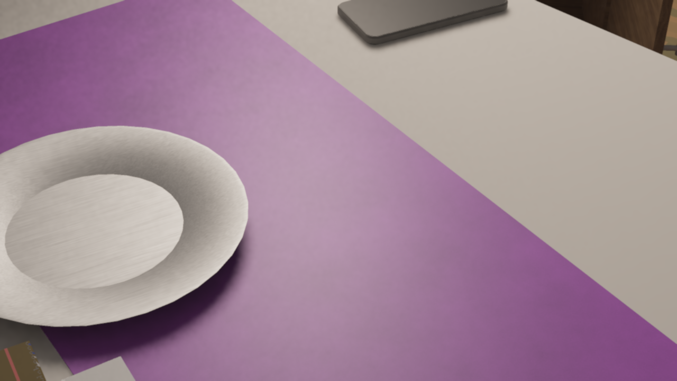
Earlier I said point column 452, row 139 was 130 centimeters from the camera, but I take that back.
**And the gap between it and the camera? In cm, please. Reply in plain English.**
The camera is 86.7 centimeters from point column 452, row 139.

